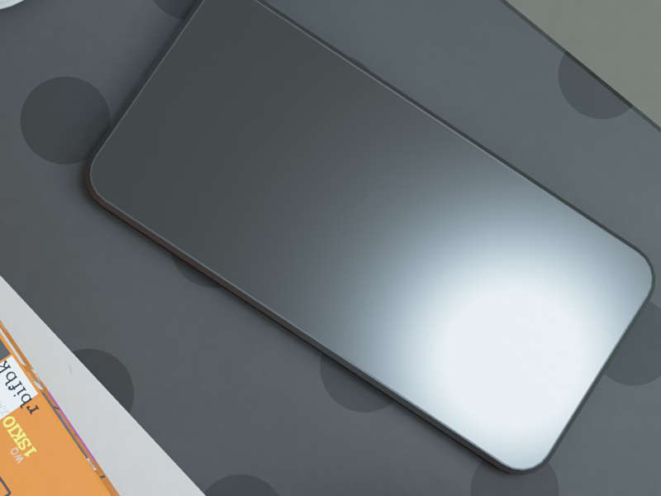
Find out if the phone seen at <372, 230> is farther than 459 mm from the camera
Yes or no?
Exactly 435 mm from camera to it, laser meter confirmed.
no
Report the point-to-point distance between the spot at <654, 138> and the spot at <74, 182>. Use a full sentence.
Going straight from the spot at <654, 138> to the spot at <74, 182> covers 155 mm.
